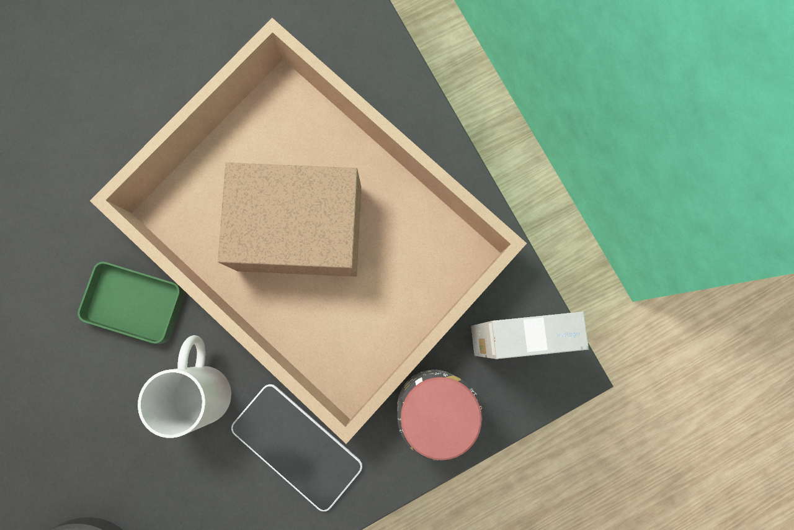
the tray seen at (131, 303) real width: 78 mm
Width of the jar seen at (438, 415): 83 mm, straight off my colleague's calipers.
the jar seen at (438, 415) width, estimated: 83 mm
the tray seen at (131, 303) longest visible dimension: 114 mm
